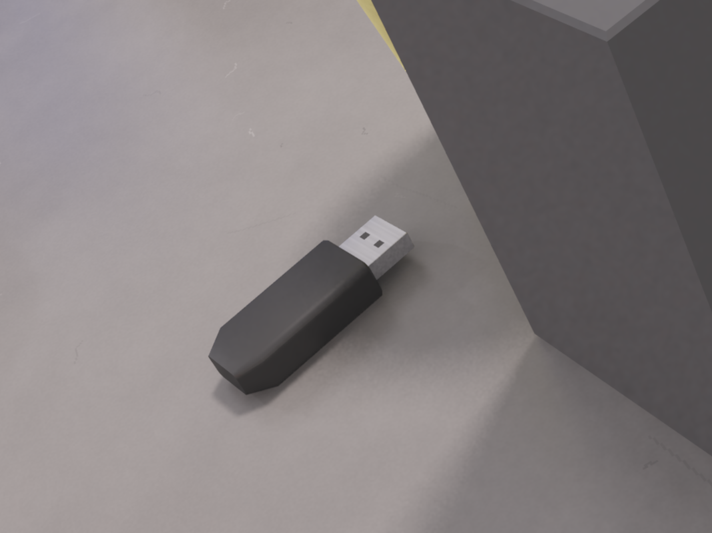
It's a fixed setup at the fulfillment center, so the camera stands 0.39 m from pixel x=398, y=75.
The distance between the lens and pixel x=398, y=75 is 0.39 m.
